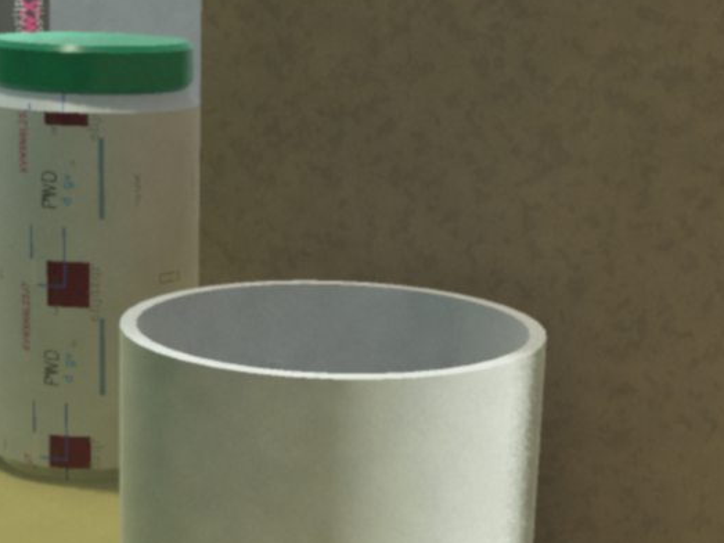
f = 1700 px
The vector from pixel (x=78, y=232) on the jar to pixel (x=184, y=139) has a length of 1.8 inches.
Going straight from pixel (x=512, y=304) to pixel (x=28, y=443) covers 9.5 inches.
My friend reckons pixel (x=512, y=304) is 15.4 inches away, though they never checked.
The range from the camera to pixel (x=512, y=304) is 14.2 inches.
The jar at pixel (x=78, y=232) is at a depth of 21 inches.
